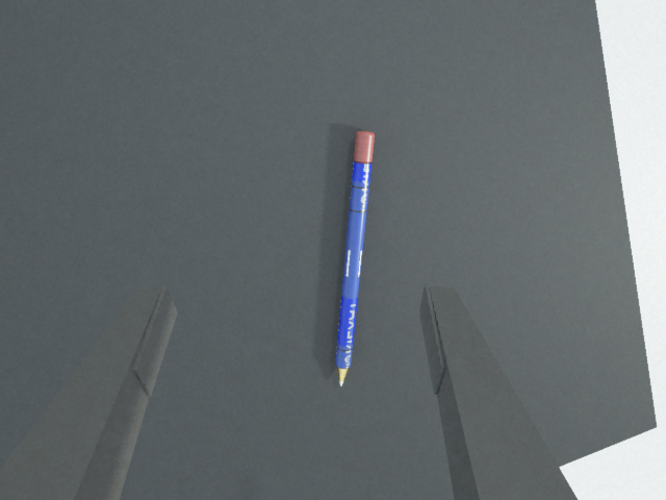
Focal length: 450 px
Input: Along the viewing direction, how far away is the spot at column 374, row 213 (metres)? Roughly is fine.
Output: I'd estimate 0.24 m.
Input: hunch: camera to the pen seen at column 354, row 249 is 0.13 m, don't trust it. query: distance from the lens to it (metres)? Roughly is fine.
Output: Approximately 0.23 m.
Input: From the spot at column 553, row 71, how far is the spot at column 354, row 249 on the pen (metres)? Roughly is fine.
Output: It comes to 0.13 m.
